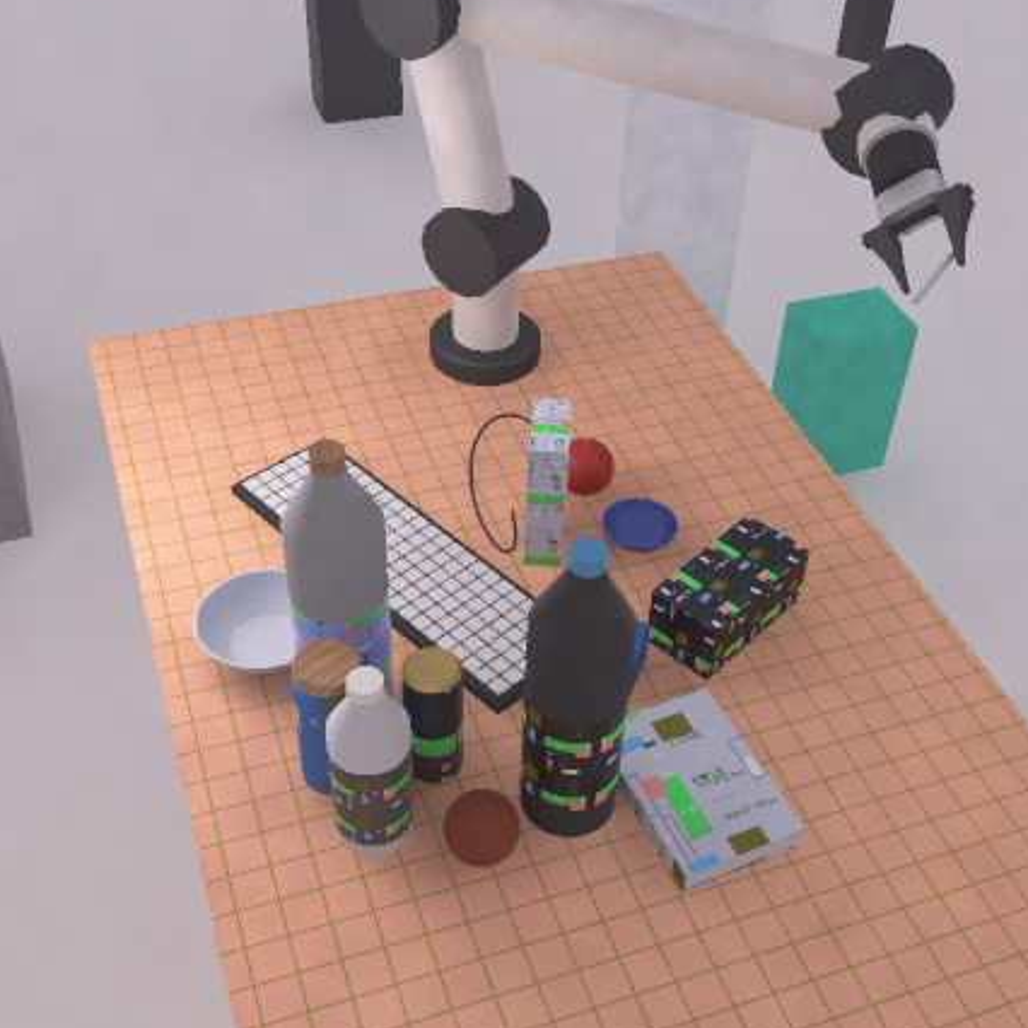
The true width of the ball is 6.2 cm.
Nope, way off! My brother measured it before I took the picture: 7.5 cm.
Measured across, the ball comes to 7.5 cm.
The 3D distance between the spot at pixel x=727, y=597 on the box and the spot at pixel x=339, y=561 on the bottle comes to 49.2 cm.
